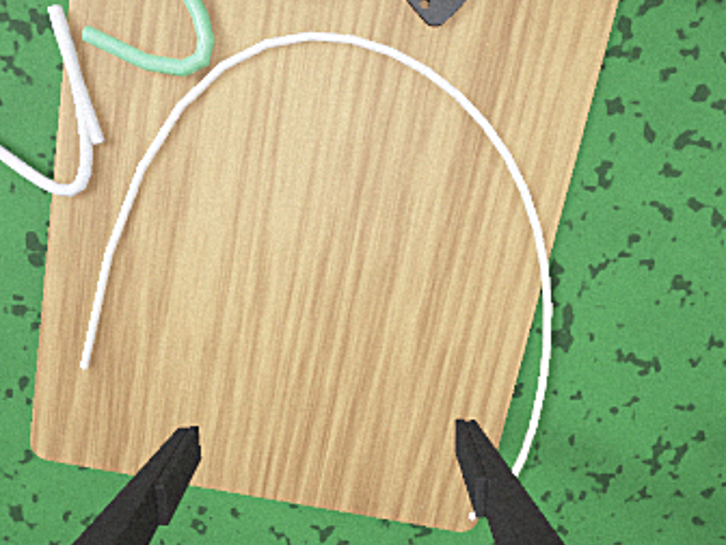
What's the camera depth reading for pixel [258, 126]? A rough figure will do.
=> 23 centimetres
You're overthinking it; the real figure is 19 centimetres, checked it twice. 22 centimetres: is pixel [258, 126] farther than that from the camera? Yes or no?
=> No
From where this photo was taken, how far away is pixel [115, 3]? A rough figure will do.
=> 18 centimetres
